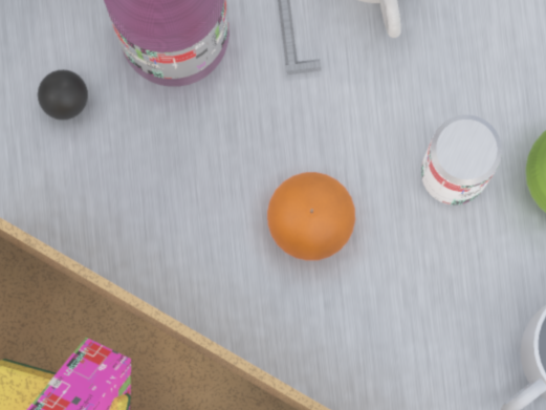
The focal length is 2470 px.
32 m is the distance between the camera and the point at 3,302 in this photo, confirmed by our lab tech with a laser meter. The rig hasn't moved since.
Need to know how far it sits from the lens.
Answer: It looks closer to 1.94 m, so I'd double-check that 32 m.
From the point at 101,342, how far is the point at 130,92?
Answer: Somewhere around 0.2 m.
